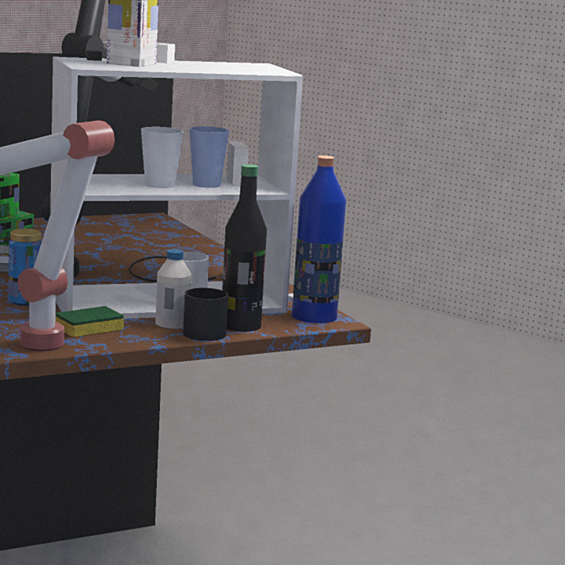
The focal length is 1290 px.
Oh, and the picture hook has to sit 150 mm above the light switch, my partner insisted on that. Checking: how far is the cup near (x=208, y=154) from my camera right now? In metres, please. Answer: 2.43
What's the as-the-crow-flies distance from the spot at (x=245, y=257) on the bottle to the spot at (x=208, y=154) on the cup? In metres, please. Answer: 0.23
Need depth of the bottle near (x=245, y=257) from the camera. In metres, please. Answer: 2.33
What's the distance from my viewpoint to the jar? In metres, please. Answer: 2.41
